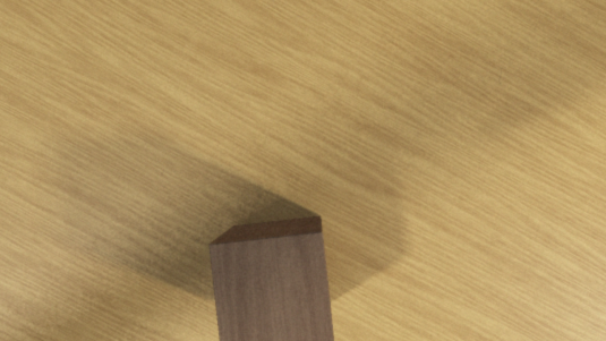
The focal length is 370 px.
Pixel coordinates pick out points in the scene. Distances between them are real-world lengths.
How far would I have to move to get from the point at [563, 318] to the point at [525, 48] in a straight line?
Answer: 16.4 cm
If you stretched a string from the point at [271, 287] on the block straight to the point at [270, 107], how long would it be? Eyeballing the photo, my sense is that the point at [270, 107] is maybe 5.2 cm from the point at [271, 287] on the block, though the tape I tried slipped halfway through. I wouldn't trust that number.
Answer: 10.3 cm
